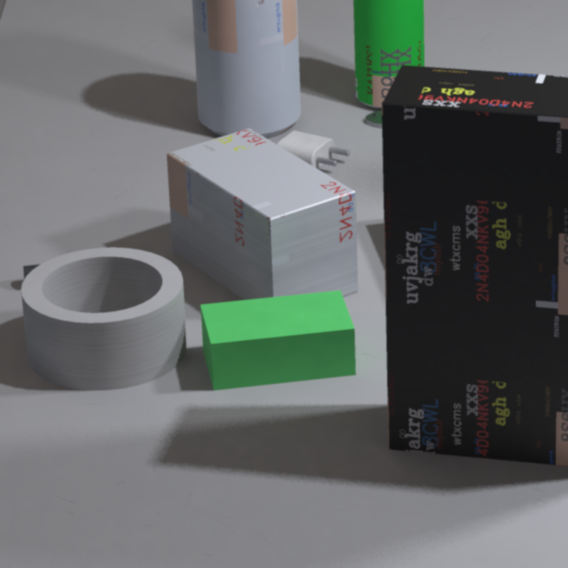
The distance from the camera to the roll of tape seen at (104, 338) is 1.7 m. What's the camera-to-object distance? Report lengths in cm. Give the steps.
Distance from the camera = 170.0 cm, as given
Answer: 170.0 cm
